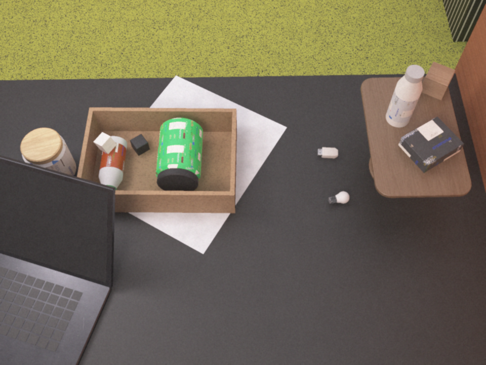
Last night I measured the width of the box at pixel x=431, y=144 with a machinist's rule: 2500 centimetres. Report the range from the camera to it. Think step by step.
2500 centimetres can't be right, so I'll go by the picture.
Real span ≈ 9.0 cm
Edges: (409, 156), (451, 131)
Span in pixels = √((451 − 409)² + (156 − 131)²) = 49 px
Focal length ≈ 570 px
Depth = focal length × real span / span in pixels = 570 × 9.0 / 49 = 104.7 cm
